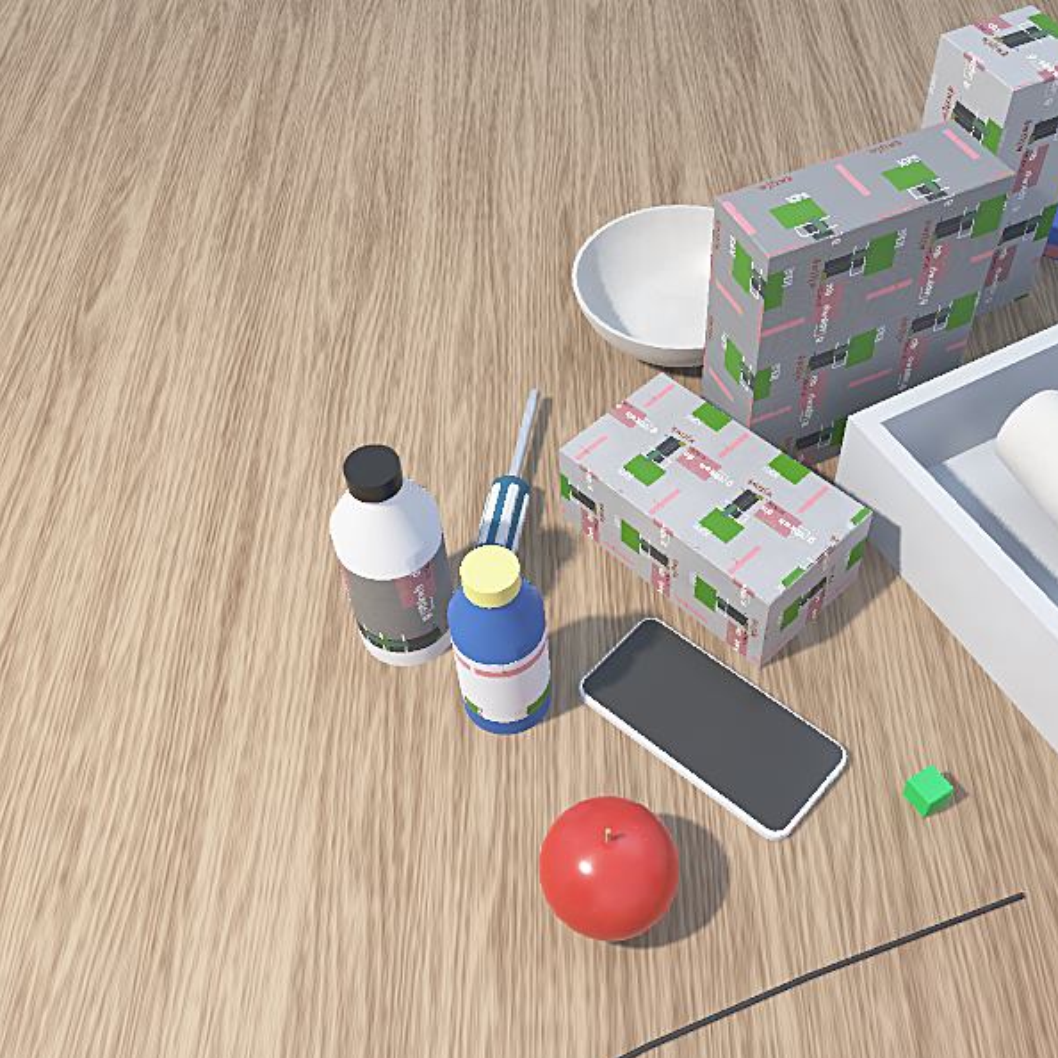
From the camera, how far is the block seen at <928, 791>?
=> 65.9 cm
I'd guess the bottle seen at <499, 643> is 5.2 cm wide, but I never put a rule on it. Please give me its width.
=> 5 cm
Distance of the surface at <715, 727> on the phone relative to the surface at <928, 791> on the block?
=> 11.8 cm
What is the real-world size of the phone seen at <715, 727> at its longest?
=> 14.3 cm
